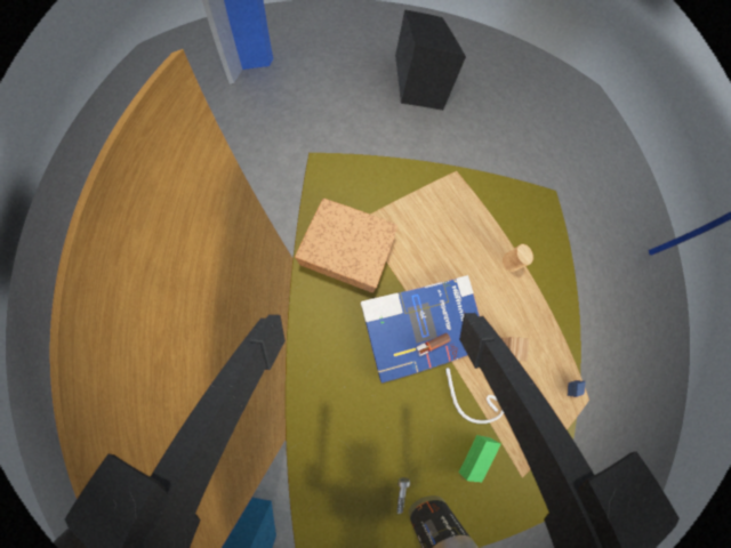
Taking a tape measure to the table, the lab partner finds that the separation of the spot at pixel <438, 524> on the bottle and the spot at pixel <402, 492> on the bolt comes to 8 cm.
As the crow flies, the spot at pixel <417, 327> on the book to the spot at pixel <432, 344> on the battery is 3.3 cm.
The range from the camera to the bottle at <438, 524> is 22.2 cm.
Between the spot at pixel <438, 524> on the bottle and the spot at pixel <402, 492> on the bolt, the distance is 8 cm.
